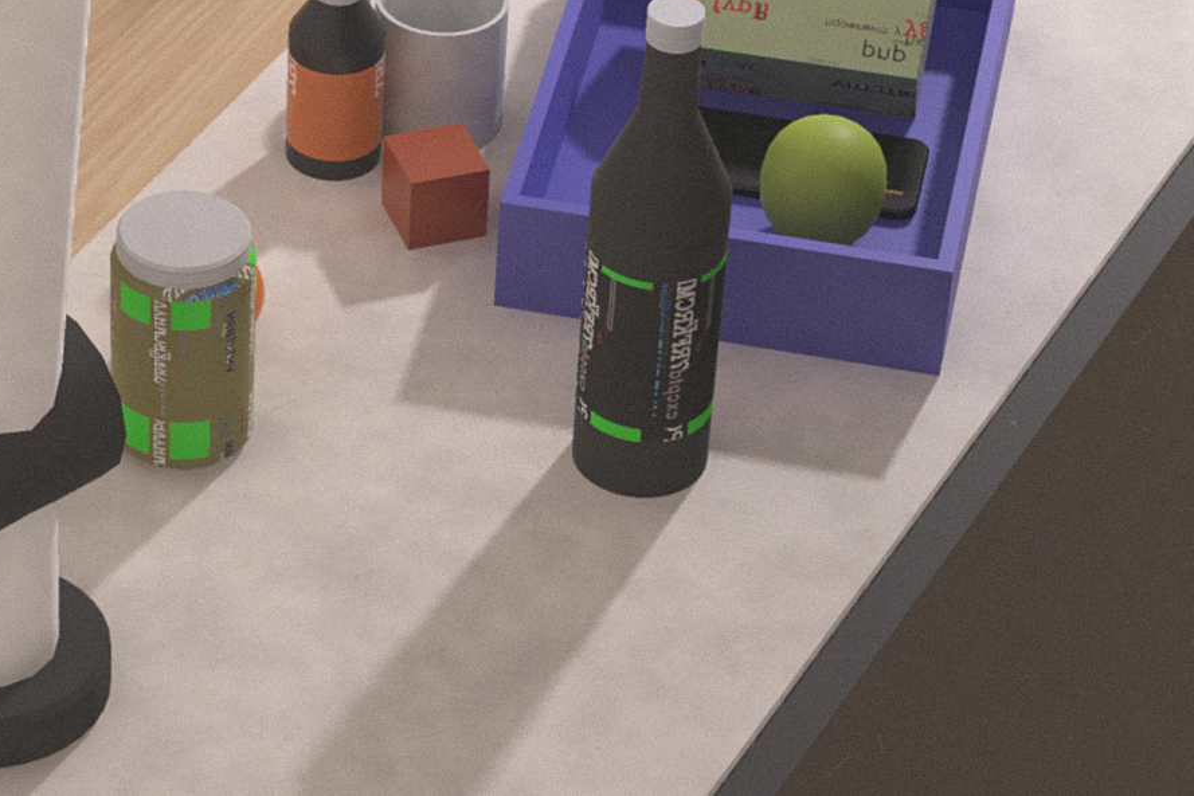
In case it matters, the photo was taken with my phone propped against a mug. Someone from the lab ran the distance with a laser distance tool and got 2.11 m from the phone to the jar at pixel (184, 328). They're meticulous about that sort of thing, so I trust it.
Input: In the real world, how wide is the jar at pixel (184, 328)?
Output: 0.06 m
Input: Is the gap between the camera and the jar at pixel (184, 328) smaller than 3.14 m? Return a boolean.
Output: True
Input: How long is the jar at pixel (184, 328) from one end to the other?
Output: 0.12 m
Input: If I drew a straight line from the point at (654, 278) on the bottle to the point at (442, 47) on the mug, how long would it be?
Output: 0.27 m
